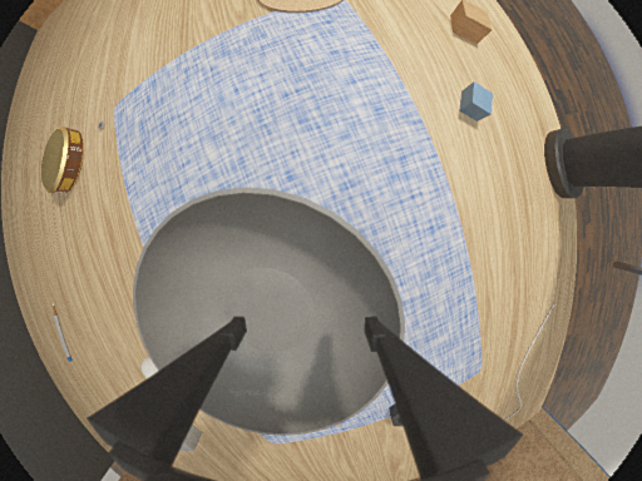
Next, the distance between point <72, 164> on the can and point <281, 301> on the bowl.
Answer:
296 mm
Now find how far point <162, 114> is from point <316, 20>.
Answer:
174 mm
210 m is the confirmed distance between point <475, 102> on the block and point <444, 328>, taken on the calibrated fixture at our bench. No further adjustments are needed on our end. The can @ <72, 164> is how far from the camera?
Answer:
149 mm
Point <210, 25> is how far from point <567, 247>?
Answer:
513 mm
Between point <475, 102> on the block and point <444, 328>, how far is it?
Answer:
It looks closer to 213 mm, so I'd double-check that 210 m.
